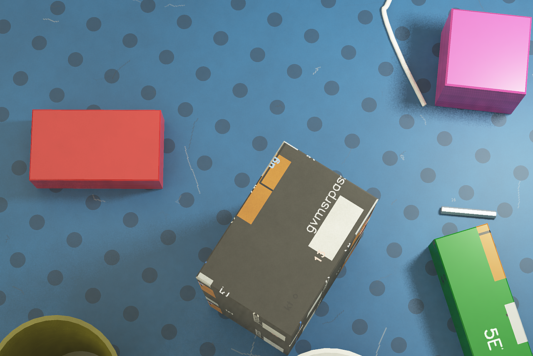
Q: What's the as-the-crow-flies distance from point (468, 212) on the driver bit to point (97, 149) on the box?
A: 270 mm
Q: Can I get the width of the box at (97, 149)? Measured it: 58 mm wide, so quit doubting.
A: 58 mm
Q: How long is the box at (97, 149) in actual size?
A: 97 mm
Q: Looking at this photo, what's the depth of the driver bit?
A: 912 mm
